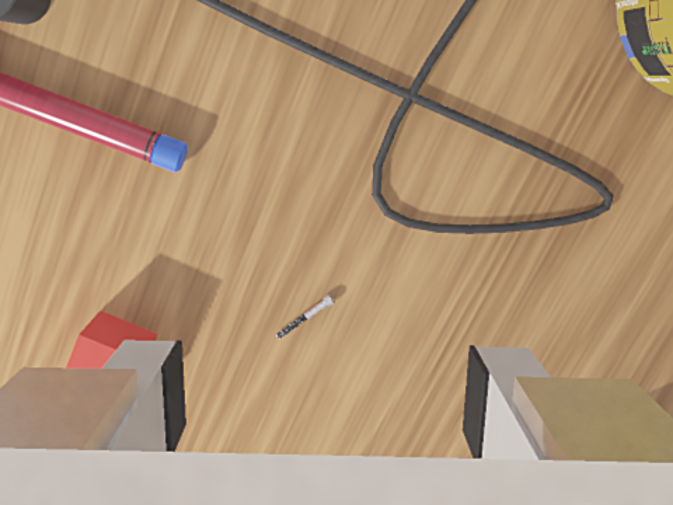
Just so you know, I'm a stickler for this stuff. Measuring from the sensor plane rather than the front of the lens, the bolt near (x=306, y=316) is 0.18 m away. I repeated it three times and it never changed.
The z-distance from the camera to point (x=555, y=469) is 0.055 m.
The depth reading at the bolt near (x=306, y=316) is 0.18 m.
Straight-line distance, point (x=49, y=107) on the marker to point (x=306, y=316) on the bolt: 0.089 m.
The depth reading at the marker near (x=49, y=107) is 0.155 m.
